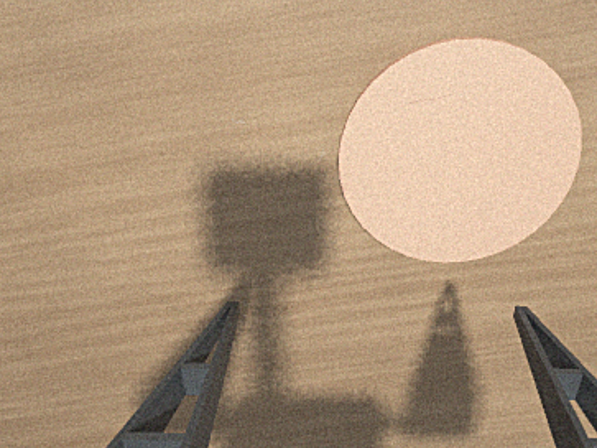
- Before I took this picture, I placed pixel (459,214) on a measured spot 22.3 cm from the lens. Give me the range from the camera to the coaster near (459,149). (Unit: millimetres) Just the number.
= 208
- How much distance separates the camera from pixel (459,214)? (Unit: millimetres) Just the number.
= 223
